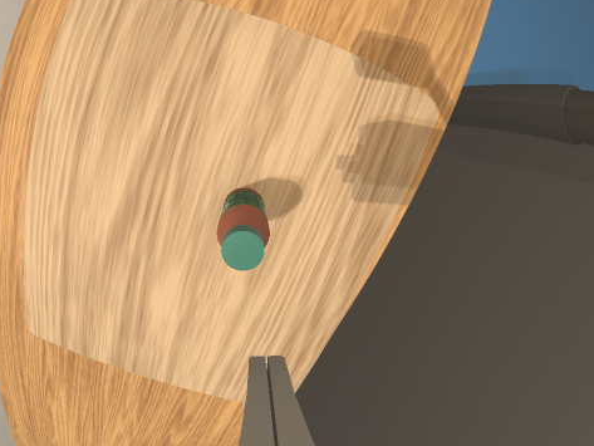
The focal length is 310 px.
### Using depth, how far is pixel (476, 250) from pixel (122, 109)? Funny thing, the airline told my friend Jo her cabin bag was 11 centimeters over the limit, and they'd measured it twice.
Straight line: 69.4 centimeters.

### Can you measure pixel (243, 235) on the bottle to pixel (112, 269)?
It comes to 21.4 centimeters.

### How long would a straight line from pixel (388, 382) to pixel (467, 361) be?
I get 24.3 centimeters.

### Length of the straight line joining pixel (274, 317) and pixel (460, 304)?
I get 45.5 centimeters.

